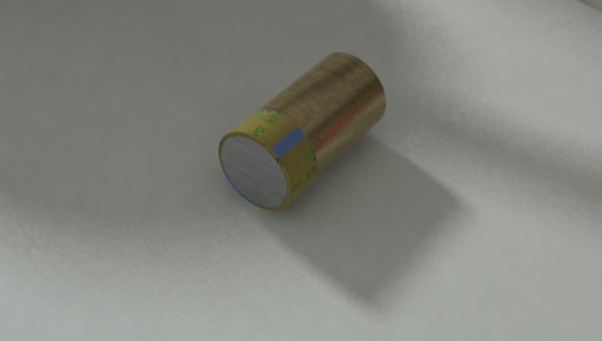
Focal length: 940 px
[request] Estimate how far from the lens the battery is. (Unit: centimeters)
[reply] Roughly 32.8 centimetres.
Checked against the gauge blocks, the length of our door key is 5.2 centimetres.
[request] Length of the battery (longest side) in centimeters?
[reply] Approximately 6.8 centimetres.
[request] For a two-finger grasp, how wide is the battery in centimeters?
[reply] 3.2 centimetres wide.
